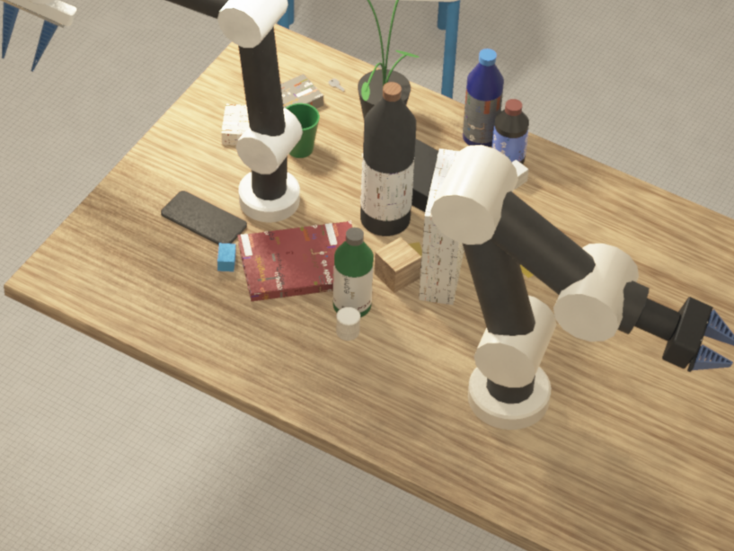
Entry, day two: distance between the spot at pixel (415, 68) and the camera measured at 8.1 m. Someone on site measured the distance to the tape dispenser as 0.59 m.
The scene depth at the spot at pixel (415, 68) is 8.1 m.
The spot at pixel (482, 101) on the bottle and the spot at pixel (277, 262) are 0.66 m apart.
